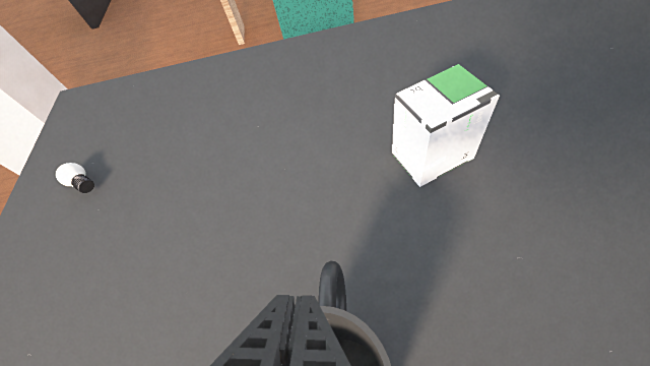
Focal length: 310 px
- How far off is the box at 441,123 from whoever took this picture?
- 238 mm
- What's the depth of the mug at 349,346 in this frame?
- 237 mm
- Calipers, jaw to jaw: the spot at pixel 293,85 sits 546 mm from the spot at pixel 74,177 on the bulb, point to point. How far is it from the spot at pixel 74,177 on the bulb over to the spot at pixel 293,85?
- 546 mm
